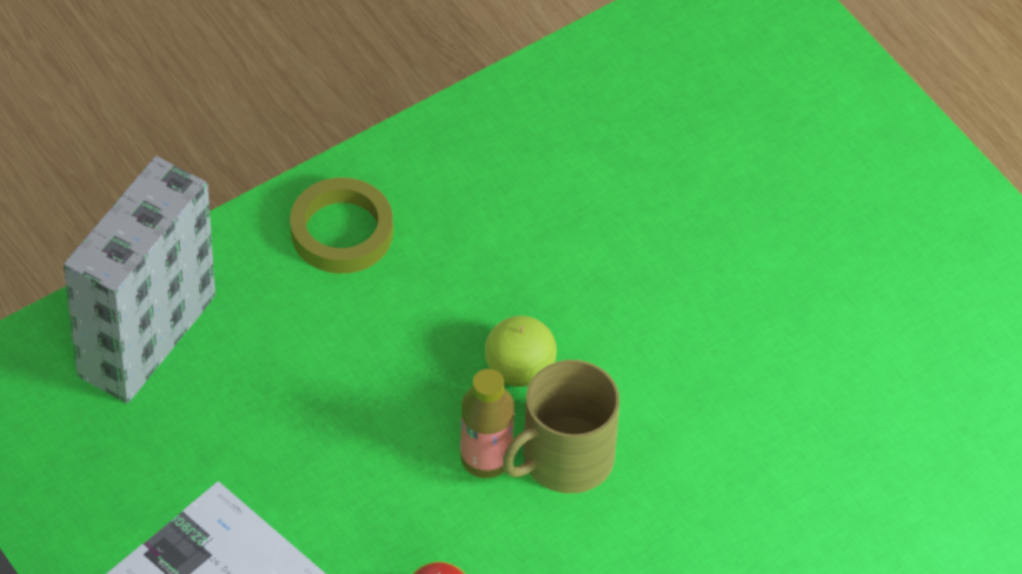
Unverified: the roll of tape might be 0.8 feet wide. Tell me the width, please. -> 0.3 feet
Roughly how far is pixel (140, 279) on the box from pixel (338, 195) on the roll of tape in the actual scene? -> 1.1 feet
